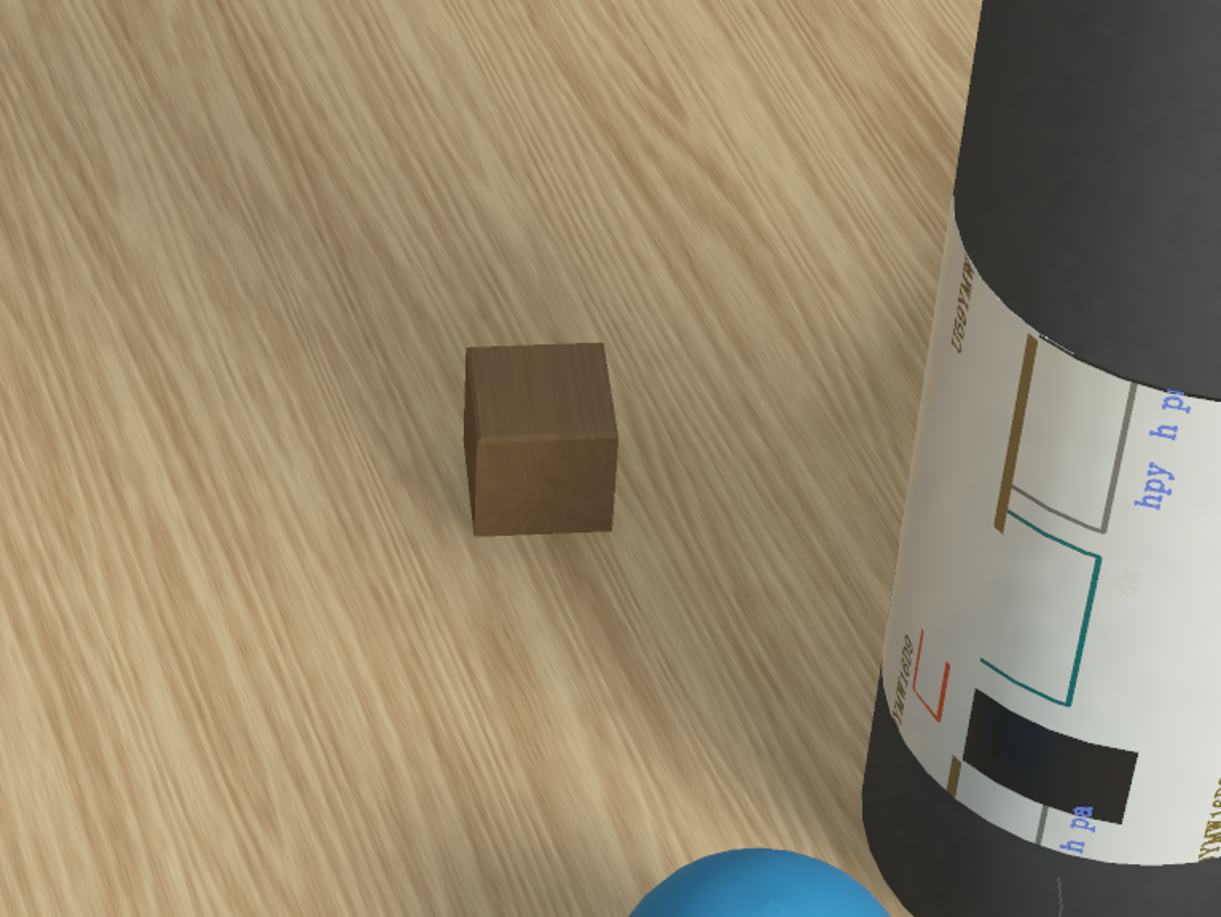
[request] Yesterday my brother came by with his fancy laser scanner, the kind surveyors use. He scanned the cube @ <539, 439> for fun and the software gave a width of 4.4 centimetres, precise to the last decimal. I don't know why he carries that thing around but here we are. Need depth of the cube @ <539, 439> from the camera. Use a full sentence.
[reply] The z-distance from the camera to the cube @ <539, 439> is 97.5 centimetres.
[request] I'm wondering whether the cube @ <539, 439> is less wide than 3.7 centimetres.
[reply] nope
